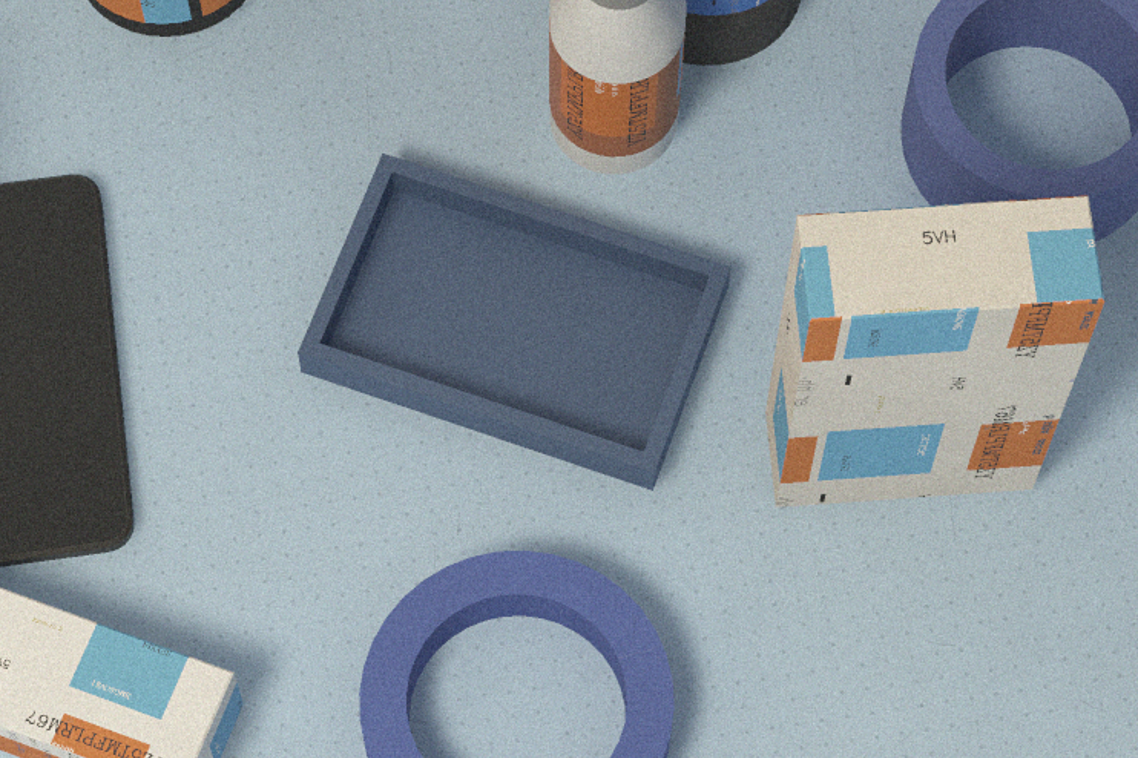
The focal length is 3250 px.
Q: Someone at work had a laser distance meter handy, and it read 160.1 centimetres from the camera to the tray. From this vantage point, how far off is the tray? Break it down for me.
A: Distance = 160.1 cm, as given
No estimate is needed, so the answer is 160.1 cm.
